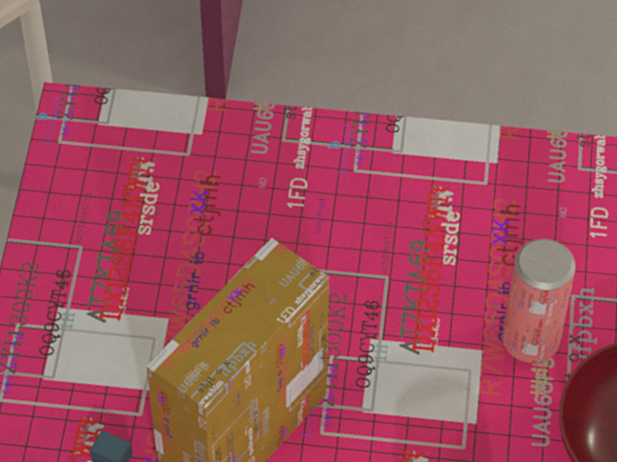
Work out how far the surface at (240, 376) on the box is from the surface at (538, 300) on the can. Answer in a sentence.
I get 0.29 m.
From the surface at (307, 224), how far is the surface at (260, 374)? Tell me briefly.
Roughly 0.31 m in a straight line.
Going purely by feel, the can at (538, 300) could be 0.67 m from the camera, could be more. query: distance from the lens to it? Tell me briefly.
Approximately 1.78 m.
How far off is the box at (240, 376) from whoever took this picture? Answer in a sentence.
It's 1.65 m away.
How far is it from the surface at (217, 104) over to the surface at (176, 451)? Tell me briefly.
~0.44 m
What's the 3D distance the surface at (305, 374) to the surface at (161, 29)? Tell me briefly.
Around 1.51 m, point to point.
